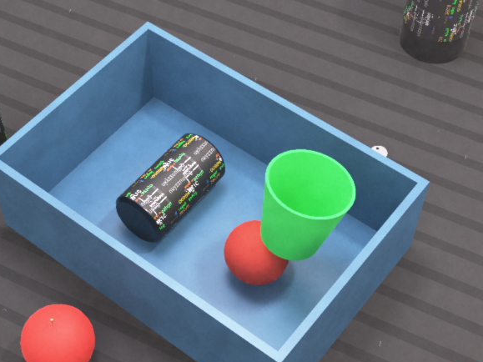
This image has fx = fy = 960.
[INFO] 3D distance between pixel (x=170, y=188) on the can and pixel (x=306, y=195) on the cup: 150 millimetres
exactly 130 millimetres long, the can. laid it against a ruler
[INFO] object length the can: 130 millimetres
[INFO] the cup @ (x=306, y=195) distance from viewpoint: 974 millimetres
